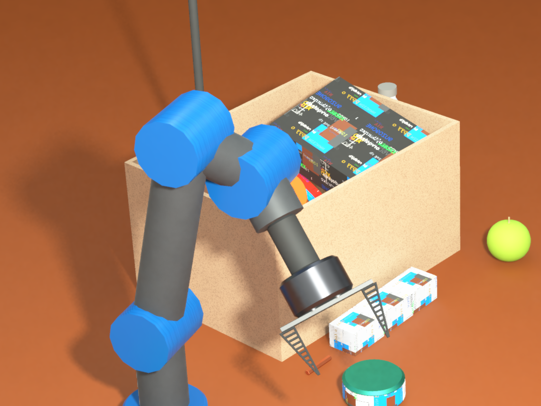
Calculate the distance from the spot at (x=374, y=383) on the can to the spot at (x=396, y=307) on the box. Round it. 0.2 m
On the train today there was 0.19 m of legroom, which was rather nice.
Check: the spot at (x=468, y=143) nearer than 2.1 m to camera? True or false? false
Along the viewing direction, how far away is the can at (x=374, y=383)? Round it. 2.4 m
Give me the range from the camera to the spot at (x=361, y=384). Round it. 2.4 m
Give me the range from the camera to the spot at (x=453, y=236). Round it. 2.7 m
